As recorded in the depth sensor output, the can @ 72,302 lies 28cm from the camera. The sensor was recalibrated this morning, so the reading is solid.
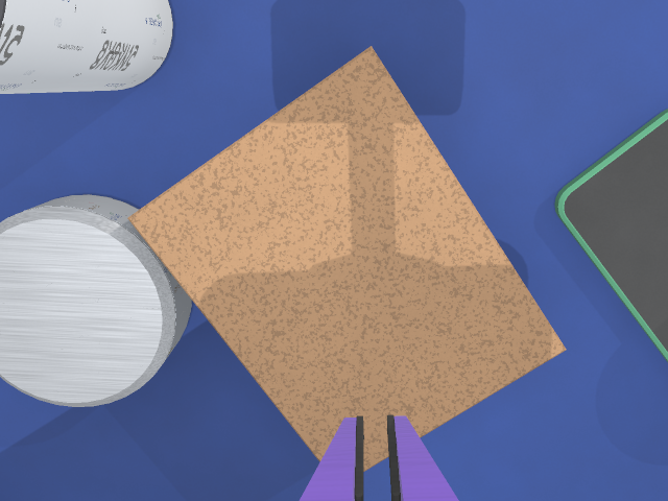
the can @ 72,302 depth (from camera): 28cm.
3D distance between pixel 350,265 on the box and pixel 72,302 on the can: 12cm.
